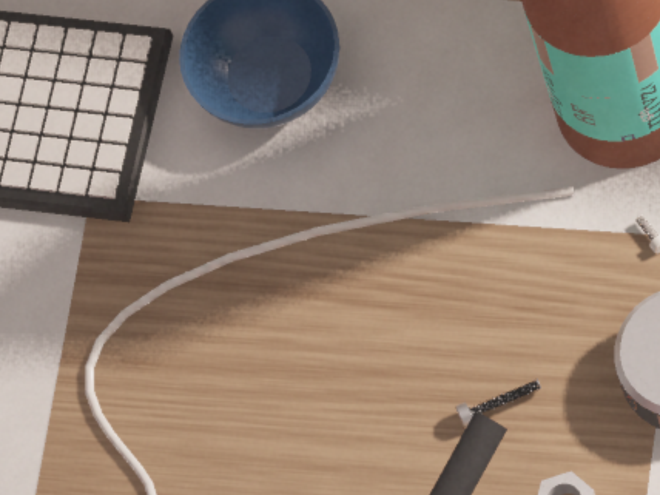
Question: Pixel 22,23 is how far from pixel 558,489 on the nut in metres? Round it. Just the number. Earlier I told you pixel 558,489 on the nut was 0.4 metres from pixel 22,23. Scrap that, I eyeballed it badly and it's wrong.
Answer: 0.5

